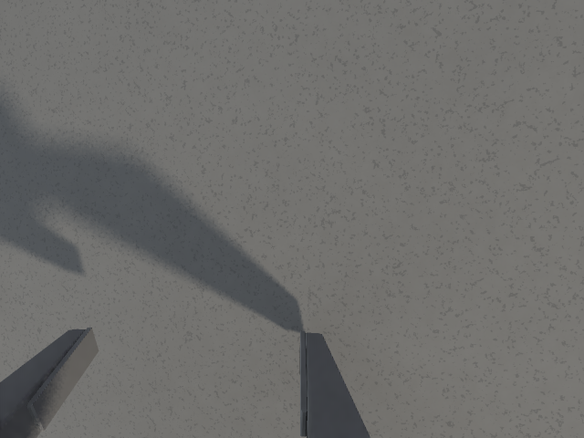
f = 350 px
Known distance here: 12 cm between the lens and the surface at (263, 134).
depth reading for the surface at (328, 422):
8.3 cm
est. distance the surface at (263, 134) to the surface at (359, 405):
10.1 cm
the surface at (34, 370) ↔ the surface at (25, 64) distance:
12.1 cm
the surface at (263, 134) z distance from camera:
12 cm
